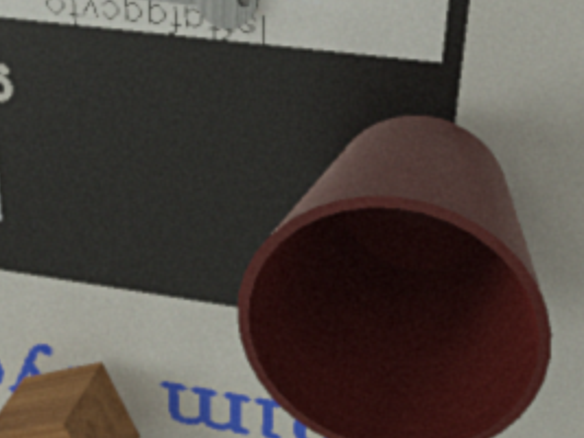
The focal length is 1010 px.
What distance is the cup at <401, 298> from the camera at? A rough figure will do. The cup at <401, 298> sits about 13in away.
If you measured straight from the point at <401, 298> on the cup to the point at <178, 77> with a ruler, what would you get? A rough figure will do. Estimated: 4in.
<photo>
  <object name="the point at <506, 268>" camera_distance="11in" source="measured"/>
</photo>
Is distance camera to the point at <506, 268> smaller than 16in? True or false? true
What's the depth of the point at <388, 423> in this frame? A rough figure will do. 10in from the camera.
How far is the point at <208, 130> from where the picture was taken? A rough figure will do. The camera is 12in from the point at <208, 130>.
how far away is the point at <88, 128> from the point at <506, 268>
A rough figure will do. 5in
